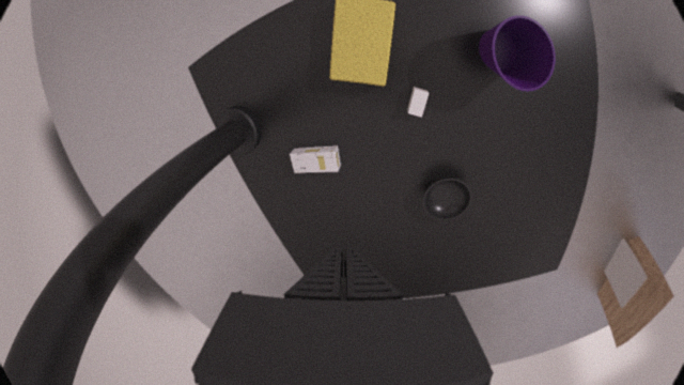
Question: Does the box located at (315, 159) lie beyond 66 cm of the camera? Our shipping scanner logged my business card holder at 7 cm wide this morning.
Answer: no

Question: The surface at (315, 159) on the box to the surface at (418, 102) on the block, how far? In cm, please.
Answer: 18

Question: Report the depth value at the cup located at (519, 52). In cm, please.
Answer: 22

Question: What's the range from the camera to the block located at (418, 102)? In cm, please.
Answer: 30

